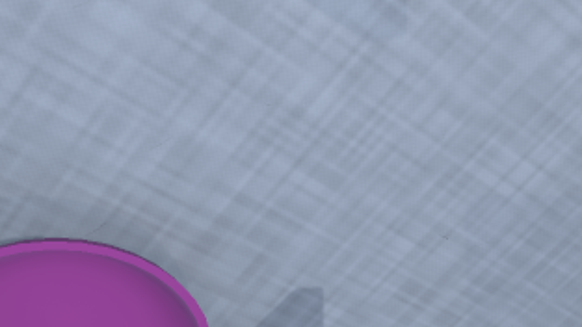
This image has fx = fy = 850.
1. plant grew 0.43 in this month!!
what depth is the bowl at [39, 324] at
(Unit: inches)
11.1
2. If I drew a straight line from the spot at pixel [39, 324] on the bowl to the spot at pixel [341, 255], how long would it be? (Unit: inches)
4
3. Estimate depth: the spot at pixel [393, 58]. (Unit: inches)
9.9
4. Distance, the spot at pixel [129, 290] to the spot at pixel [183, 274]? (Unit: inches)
0.7
